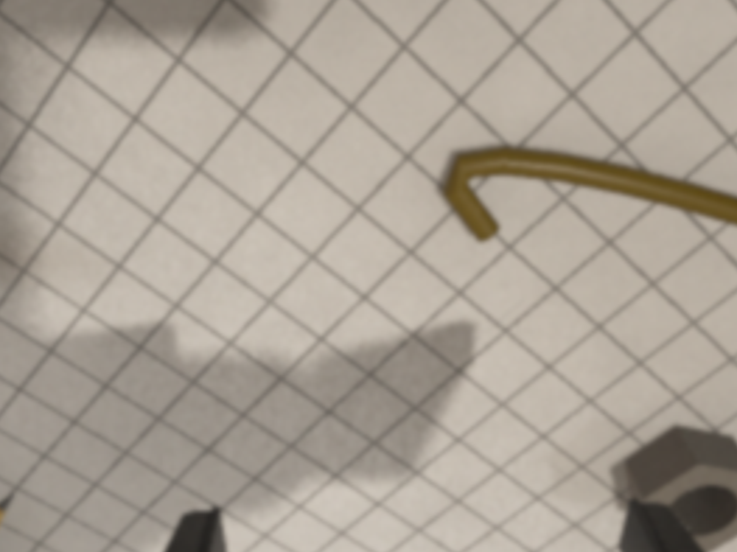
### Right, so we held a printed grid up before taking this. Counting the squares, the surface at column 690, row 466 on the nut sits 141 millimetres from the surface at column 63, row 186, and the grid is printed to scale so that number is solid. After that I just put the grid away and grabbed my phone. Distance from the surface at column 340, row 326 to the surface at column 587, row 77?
It comes to 68 millimetres.

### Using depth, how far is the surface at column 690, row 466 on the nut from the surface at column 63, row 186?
Straight line: 141 millimetres.

